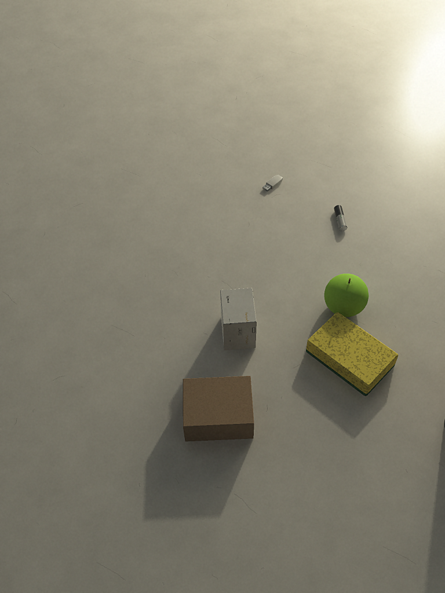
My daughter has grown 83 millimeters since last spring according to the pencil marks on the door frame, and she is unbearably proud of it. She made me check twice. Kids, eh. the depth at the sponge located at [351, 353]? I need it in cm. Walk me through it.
Actual span ≈ 7.9 cm
Edge pixels: (335, 373), (366, 332)
Span in pixels = sqrt((366 - 335)^2 + (373 - 332)^2) = 51 px
Focal length ≈ 660 px
Depth = focal length * actual span / span in pixels = 660 * 7.9 / 51 = 102.2 cm
